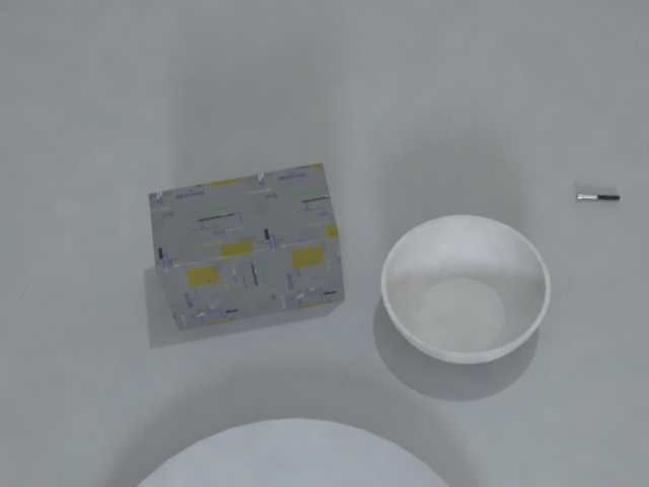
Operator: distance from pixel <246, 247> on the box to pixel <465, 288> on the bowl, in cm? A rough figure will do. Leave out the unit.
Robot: 16
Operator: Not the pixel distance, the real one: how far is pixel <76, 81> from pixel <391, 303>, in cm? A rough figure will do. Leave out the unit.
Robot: 36
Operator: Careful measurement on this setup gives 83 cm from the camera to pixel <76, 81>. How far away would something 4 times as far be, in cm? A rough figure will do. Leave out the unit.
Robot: 332
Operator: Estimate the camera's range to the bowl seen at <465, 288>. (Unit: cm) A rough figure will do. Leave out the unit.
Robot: 68
